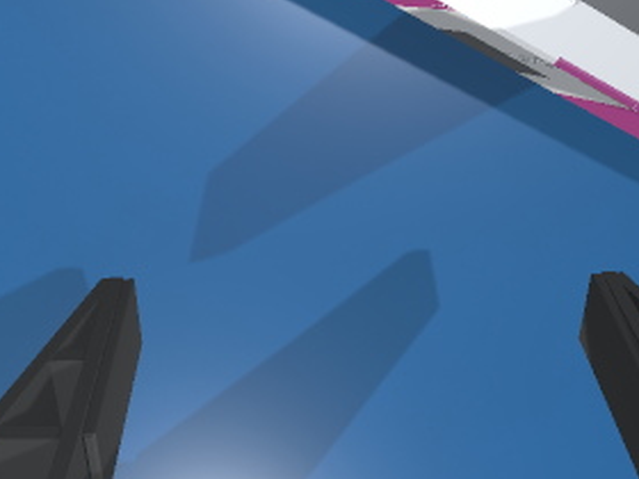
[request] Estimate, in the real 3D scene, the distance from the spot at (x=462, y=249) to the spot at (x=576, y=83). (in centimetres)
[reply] 3.9
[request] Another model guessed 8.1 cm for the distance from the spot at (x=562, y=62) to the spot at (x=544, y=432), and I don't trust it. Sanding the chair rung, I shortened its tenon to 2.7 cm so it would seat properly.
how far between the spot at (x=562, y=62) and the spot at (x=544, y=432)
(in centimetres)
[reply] 8.3
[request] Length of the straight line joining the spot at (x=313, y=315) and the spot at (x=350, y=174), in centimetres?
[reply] 2.6
